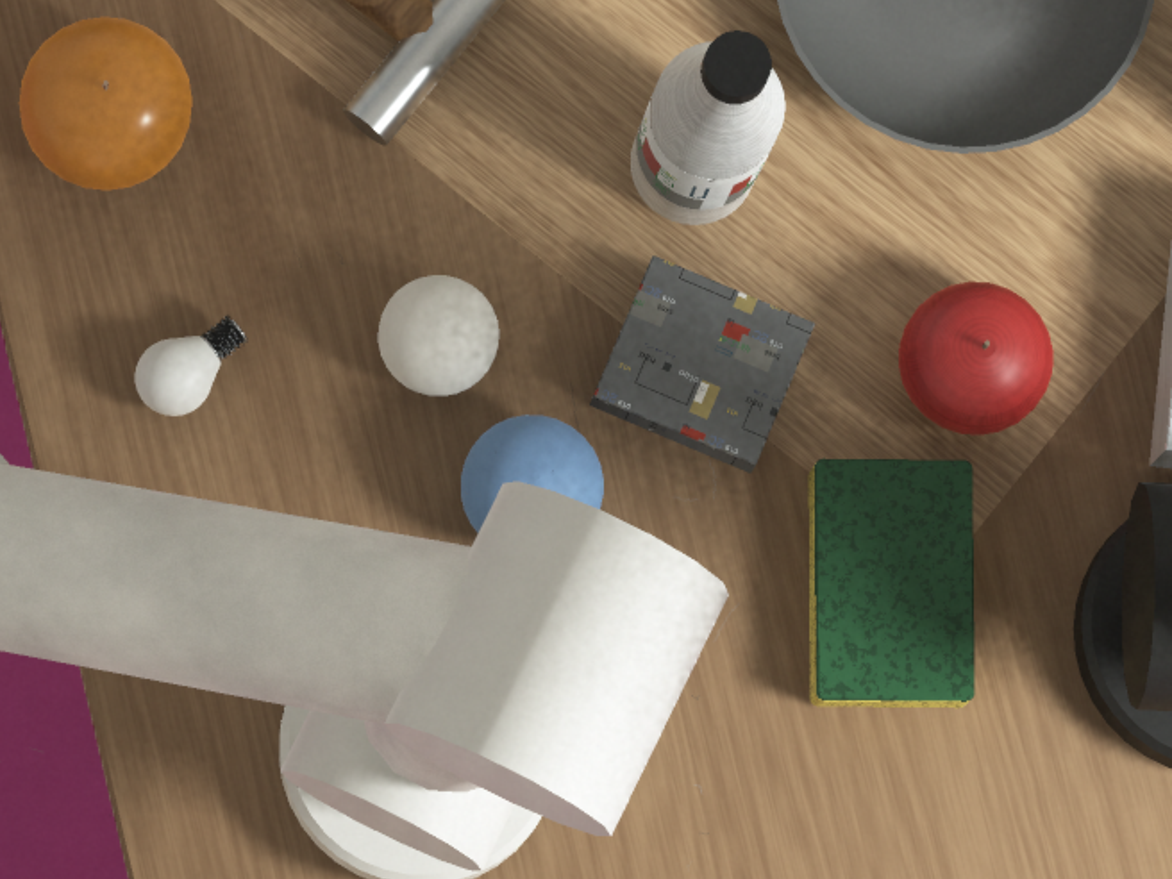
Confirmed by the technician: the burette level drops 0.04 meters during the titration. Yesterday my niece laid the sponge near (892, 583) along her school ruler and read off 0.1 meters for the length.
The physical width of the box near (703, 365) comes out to 0.07 meters.
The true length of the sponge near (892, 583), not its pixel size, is 0.1 meters.
